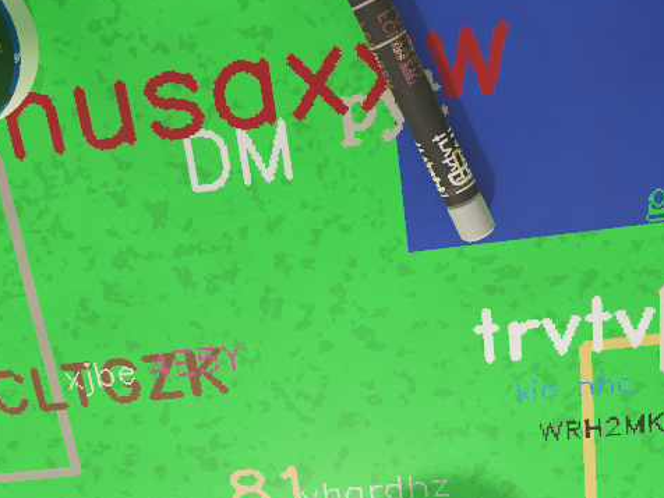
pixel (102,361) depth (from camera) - 10.4 inches
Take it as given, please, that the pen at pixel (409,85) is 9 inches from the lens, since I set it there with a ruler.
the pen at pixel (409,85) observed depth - 9 inches
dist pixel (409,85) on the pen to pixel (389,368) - 3.3 inches
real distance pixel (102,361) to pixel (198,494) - 2.1 inches
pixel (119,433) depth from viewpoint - 10.7 inches
